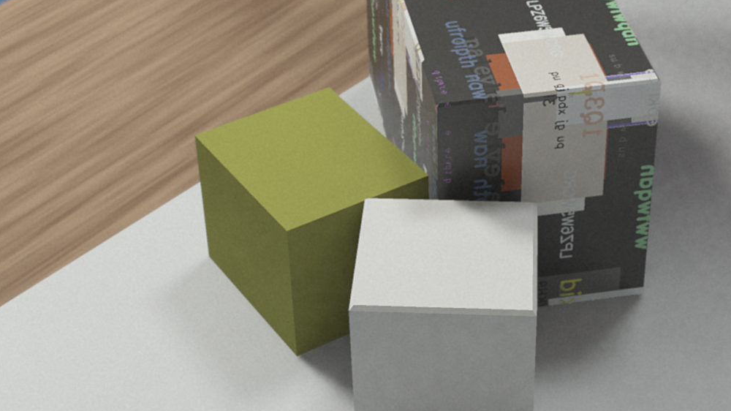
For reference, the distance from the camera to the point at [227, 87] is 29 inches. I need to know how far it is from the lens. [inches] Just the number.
29
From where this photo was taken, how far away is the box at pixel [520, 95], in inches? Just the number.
21.6
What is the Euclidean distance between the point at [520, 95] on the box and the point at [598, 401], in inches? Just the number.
4.3
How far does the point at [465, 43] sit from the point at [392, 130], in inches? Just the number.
4
